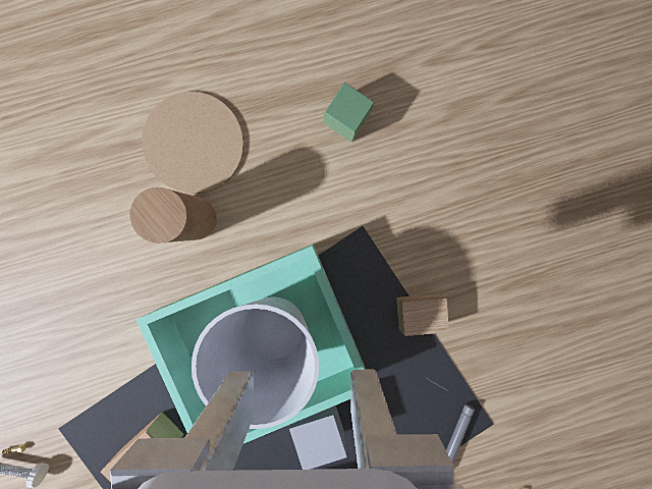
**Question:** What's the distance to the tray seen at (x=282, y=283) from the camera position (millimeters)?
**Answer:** 310 millimetres.

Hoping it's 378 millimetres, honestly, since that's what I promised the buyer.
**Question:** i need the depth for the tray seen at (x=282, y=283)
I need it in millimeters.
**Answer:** 310 millimetres.

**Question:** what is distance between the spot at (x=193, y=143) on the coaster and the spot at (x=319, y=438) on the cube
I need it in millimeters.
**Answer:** 286 millimetres.

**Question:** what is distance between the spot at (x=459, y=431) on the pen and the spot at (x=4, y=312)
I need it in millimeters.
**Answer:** 448 millimetres.

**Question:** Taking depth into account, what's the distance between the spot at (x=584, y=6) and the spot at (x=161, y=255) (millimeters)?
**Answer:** 462 millimetres.

